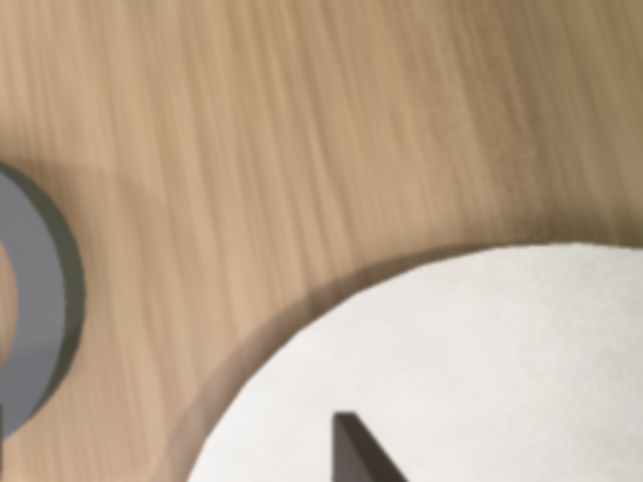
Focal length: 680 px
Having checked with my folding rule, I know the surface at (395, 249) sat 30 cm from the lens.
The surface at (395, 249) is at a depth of 30 cm.
